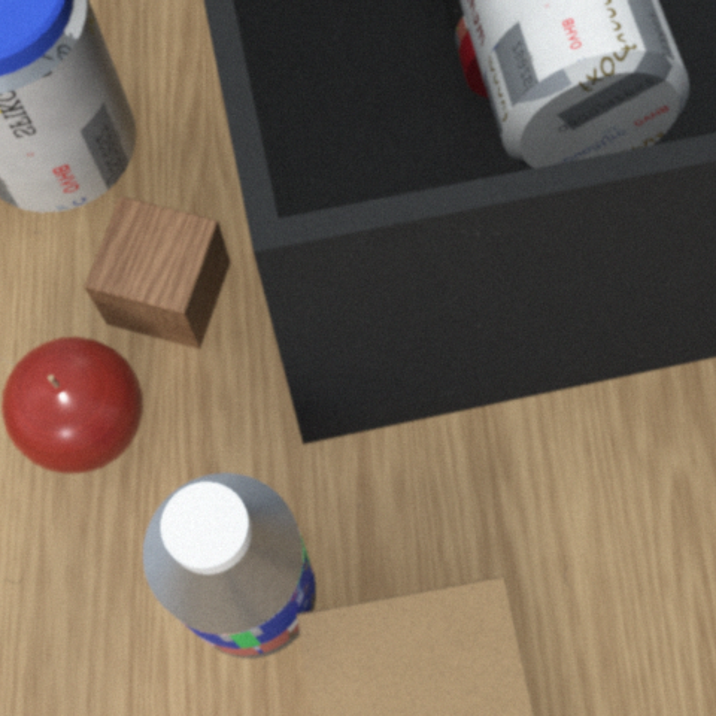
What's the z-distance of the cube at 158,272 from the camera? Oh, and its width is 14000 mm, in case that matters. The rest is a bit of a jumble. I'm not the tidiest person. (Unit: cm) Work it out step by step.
14000 mm can't be right, so I'll go by the picture.
Real size: about 6.5 cm
Edges: (97, 255), (221, 288)
Size in the image = sqrt((221 - 97)^2 + (288 - 255)^2) = 128 px
Focal length: about 1200 px
Depth = focal length * real size / size in the image = 1200 * 6.5 / 128 = 60.9 cm
